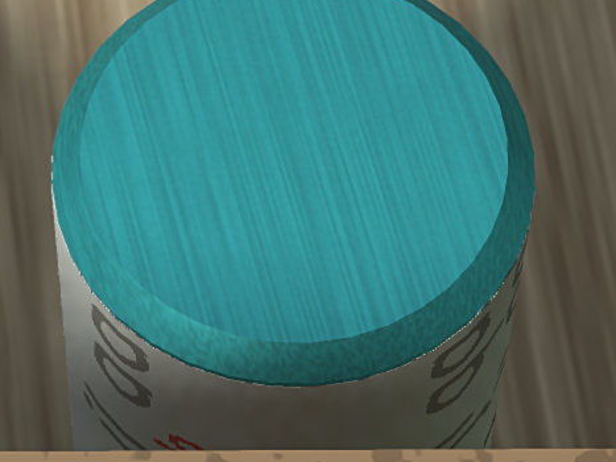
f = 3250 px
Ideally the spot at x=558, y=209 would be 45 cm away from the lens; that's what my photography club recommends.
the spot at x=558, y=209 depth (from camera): 57.8 cm.
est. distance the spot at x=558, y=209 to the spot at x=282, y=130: 14.4 cm.
